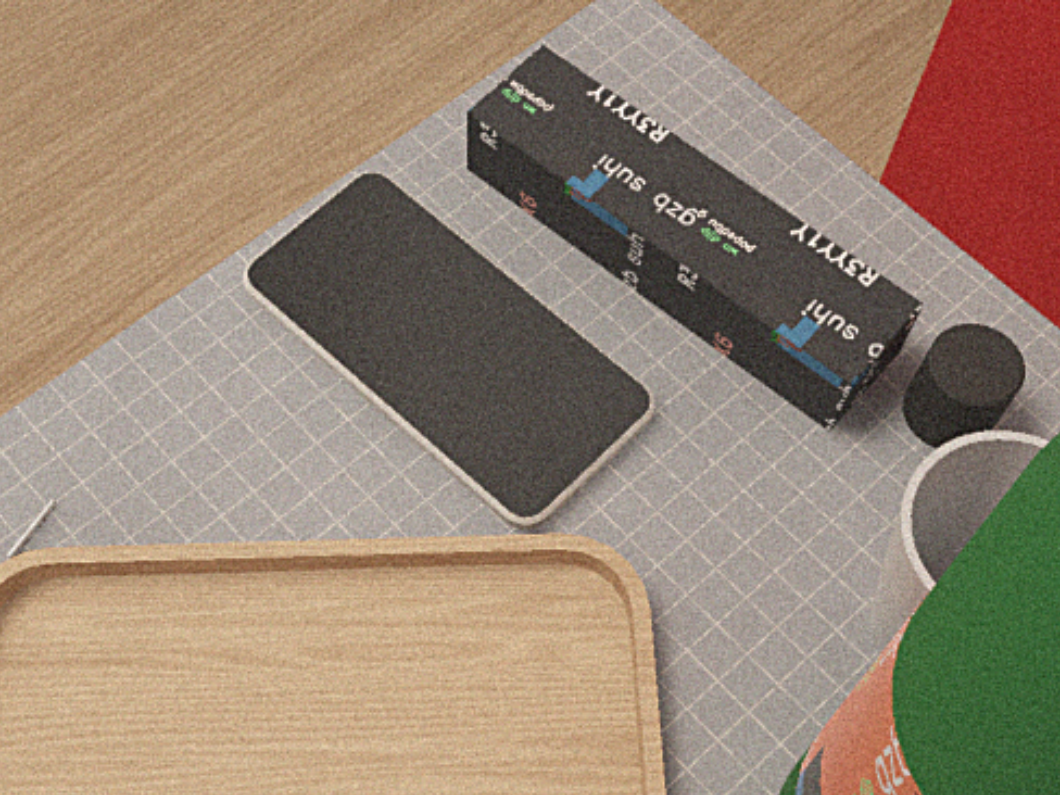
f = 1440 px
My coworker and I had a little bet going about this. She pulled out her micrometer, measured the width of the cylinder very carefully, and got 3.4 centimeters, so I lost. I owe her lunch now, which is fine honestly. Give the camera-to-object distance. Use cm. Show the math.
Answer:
Physical size ~ 3.4 cm (given)
Edges: (923, 361), (1003, 414)
Size in the image = sqrt((1003 - 923)**2 + (414 - 361)**2) = 96 px
Depth = focal length * physical size / size in the image = 1440 * 3.4 / 96 = 51.0 cm
